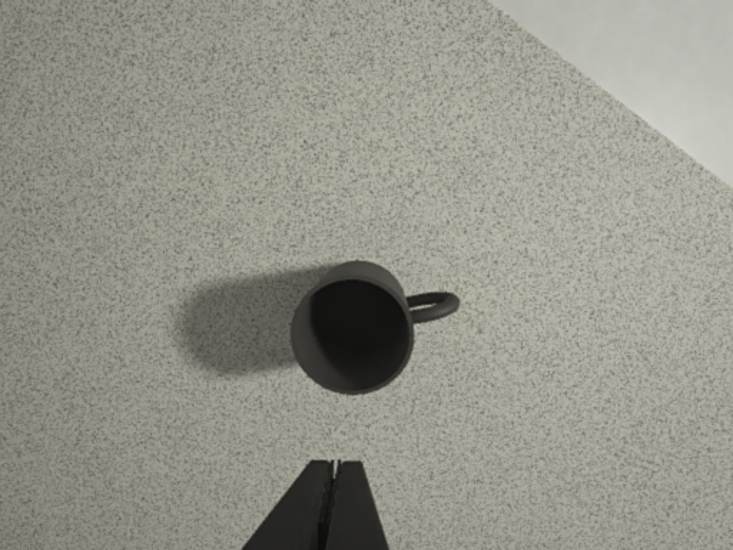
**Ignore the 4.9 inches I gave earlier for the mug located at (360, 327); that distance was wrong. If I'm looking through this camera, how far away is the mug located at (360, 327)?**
14 inches.

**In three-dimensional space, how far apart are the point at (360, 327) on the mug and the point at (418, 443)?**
4.6 inches.

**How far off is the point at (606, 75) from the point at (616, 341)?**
38.5 inches.

